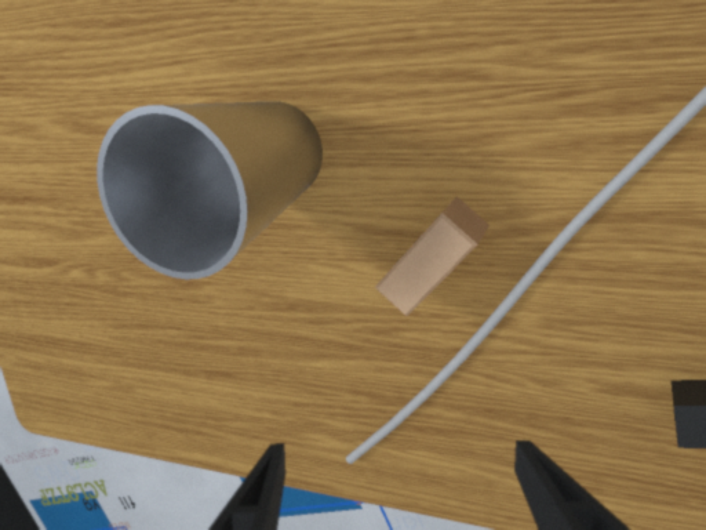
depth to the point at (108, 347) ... 17.6 inches
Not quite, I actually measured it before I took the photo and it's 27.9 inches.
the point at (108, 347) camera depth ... 27.9 inches
